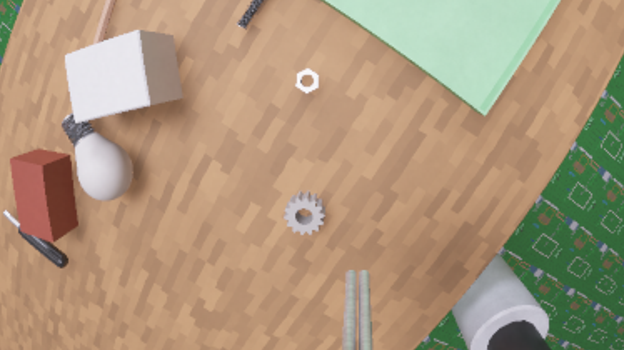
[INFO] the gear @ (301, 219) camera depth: 30.5 centimetres
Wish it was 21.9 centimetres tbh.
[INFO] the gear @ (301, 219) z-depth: 30.5 centimetres
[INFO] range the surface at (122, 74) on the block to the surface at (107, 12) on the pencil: 9.1 centimetres
